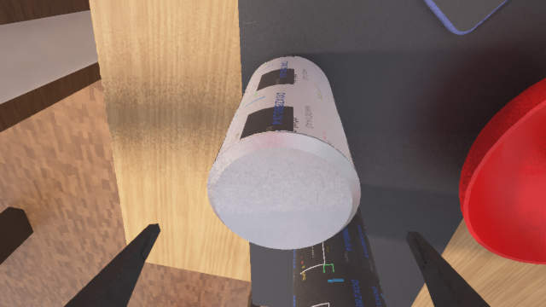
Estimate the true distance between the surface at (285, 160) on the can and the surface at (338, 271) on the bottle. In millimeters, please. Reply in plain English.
Between the surface at (285, 160) on the can and the surface at (338, 271) on the bottle, the distance is 117 millimeters.
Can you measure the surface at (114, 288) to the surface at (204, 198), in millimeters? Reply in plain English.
A straight line from the surface at (114, 288) to the surface at (204, 198) would be 197 millimeters long.
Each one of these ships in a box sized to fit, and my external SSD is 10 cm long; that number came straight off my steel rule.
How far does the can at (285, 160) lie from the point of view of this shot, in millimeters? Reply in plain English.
Relative to the camera, the can at (285, 160) sits at a depth of 100 millimeters.
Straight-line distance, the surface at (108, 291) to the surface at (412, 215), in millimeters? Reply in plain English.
The distance from the surface at (108, 291) to the surface at (412, 215) is 273 millimeters.
